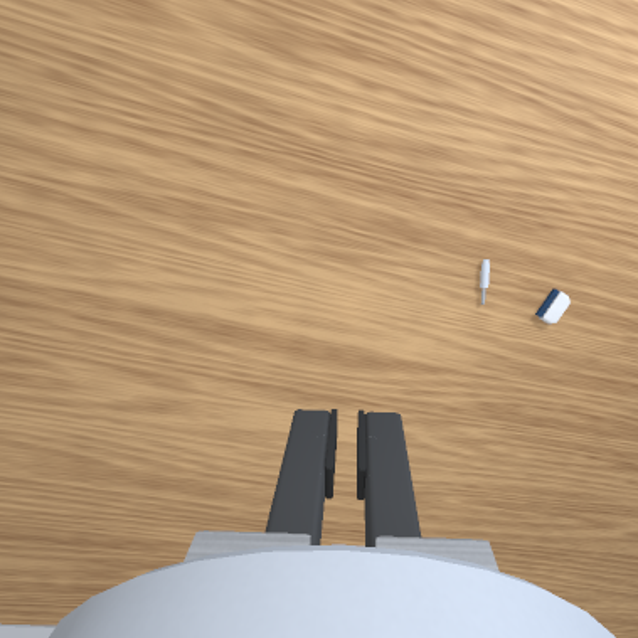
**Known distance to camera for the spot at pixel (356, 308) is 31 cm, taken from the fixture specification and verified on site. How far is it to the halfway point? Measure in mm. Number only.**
155

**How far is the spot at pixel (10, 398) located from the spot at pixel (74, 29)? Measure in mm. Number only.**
274

